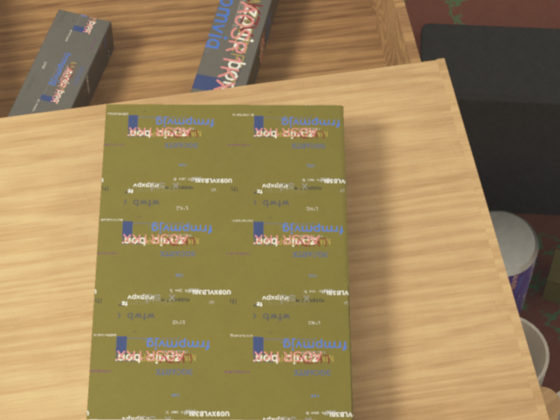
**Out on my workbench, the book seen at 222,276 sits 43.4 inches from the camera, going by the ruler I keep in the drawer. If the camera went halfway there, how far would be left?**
It works out to 21.7 inches.

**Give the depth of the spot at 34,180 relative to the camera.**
The camera is 46.5 inches from the spot at 34,180.

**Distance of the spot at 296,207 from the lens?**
It's 44.6 inches away.

